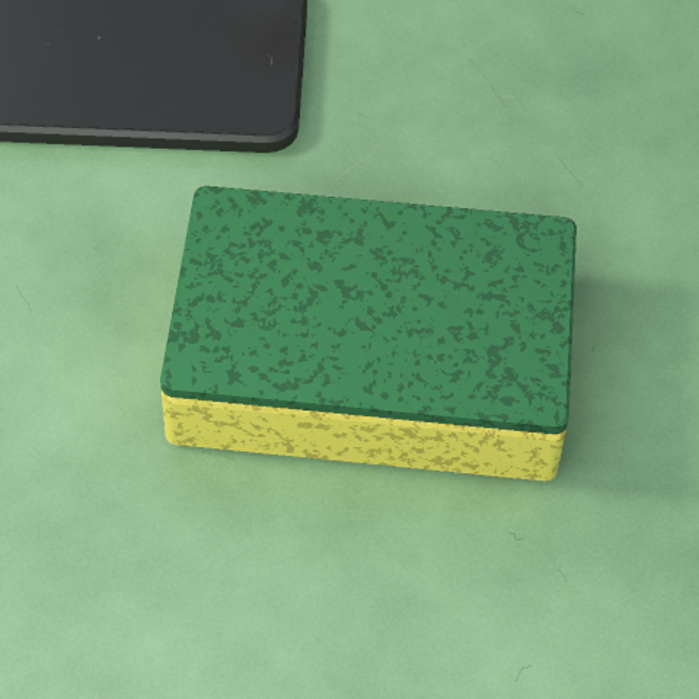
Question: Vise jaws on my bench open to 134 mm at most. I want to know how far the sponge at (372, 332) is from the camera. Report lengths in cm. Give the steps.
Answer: Physical size ≈ 7.9 cm
Opposite edges: (358, 462), (383, 201)
Size in pixels = √((383 - 358)² + (462 - 201)²) = 262 px
Focal length ≈ 1980 px
Depth = focal length × physical size / size in pixels = 1980 × 7.9 / 262 = 59.7 cm
